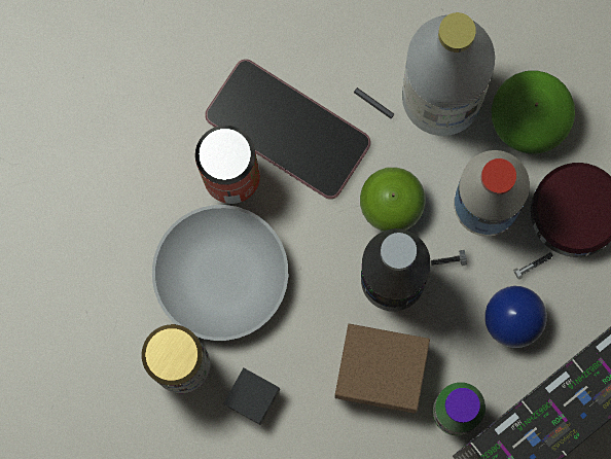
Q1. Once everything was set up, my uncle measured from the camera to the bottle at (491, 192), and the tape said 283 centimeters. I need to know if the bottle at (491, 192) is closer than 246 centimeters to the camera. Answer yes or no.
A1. no

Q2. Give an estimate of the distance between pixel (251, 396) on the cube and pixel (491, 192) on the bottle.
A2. 41 centimeters

